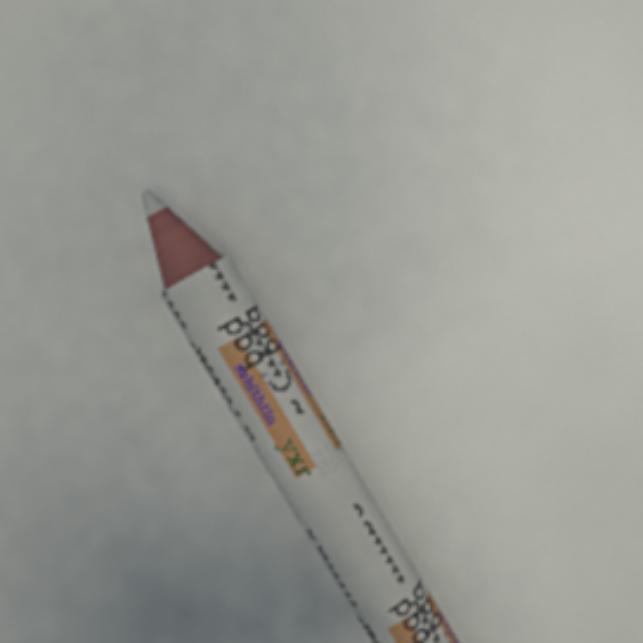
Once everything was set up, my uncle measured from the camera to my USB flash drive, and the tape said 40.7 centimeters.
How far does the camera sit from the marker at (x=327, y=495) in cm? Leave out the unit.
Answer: 20.6
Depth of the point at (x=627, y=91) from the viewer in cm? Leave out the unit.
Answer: 20.1
